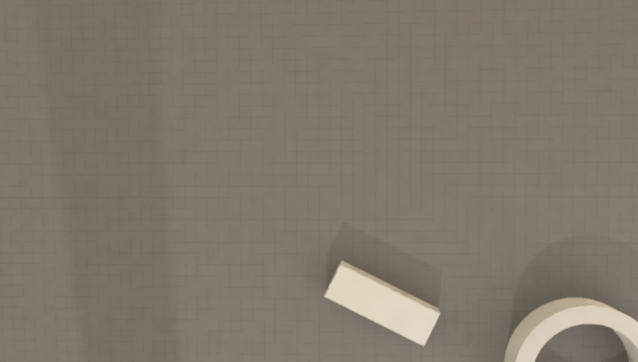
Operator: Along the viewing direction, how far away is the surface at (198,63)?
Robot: 359 millimeters
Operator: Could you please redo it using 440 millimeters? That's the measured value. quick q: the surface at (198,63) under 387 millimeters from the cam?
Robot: No
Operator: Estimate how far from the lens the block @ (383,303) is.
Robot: 395 millimeters
